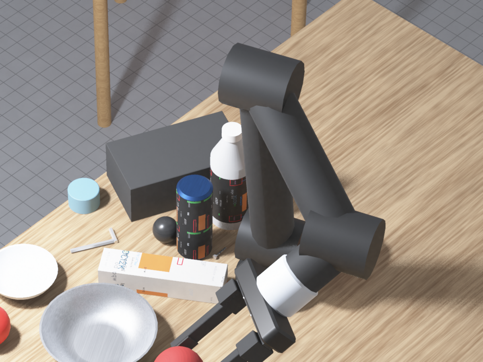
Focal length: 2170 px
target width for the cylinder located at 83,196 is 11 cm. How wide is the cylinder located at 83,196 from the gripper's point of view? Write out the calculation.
Depth ≈ 326.2 cm
Edge pixels: (68, 196), (99, 195)
Apparent size = sqrt((99 - 68)^2 + (196 - 195)^2) = 31 px
True size = depth * apparent size / focal length = 326.2 * 31 / 2170 = 4.7 cm
